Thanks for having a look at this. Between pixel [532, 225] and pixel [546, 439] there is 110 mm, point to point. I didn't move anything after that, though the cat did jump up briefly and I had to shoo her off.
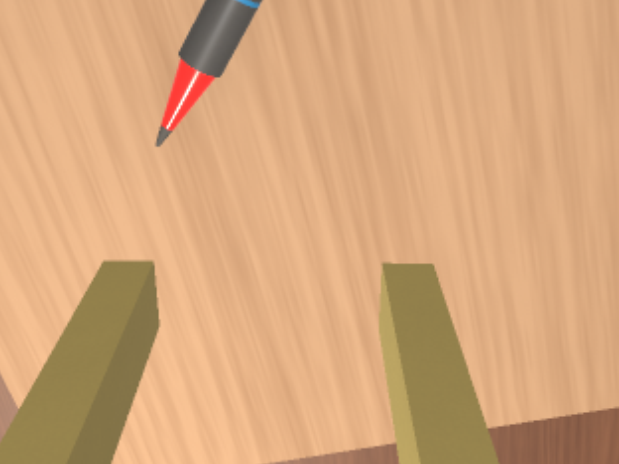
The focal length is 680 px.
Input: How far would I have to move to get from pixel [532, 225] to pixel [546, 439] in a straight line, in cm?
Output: 11 centimeters.
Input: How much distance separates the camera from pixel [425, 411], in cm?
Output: Approx. 10.9 centimeters.
